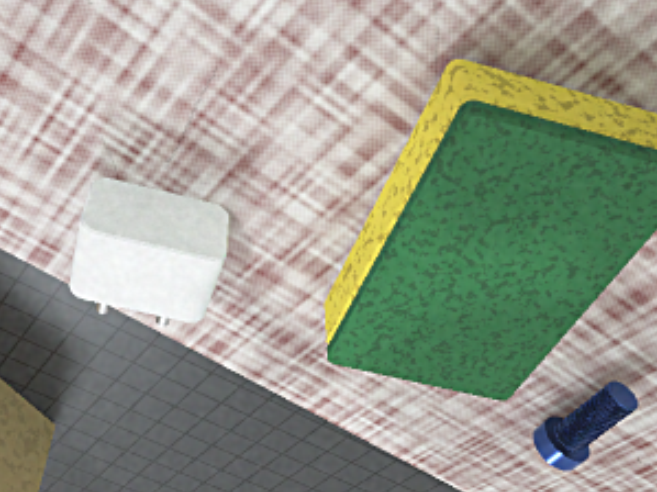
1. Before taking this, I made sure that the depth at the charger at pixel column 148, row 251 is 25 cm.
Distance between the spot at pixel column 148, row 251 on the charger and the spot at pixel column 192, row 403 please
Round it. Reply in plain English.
13 cm
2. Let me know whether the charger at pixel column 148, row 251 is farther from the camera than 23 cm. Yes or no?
yes
